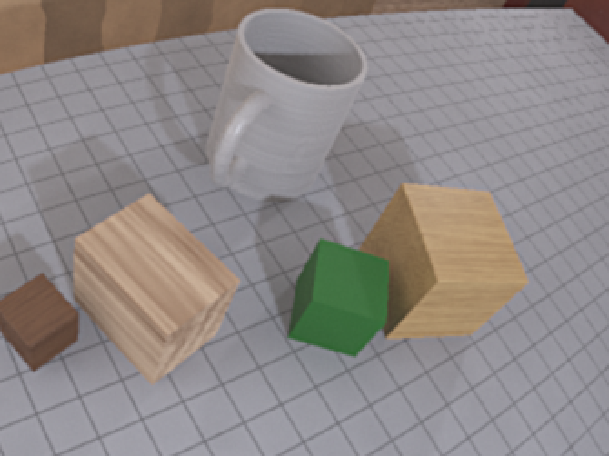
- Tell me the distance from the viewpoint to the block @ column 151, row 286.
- 25.1 centimeters.
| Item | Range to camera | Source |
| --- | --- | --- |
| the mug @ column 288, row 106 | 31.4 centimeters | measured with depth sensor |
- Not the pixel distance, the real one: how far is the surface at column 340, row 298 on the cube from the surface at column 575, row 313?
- 21.3 centimeters.
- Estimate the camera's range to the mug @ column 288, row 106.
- 31.4 centimeters.
